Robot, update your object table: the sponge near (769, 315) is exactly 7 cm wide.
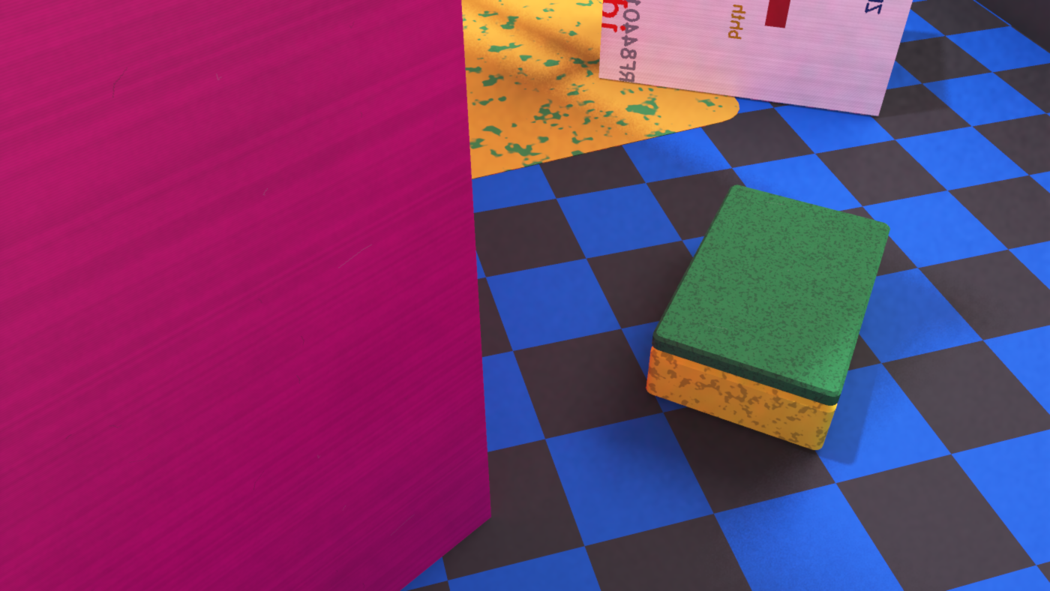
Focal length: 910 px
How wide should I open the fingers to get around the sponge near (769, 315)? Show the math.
True span ≈ 7.0 cm (from the question)
Answer: 7.0 cm
